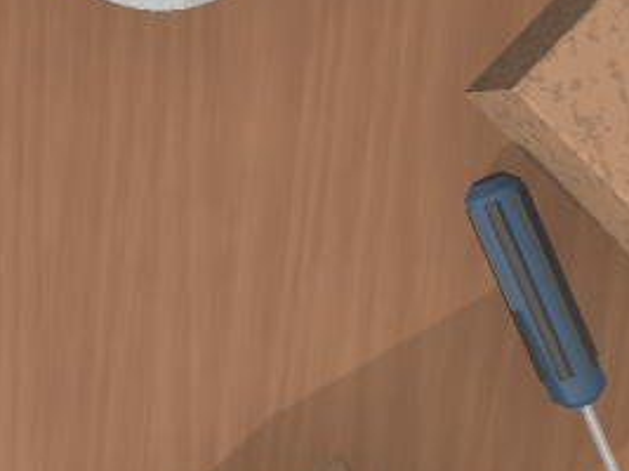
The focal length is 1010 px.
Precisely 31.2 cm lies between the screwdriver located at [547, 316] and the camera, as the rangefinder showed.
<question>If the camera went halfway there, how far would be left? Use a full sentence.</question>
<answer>Going by the figure you gave, it's 15.6 cm.</answer>
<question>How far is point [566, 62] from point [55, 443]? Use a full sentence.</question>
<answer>Taking depth into account, point [566, 62] and point [55, 443] are 19.7 cm apart.</answer>
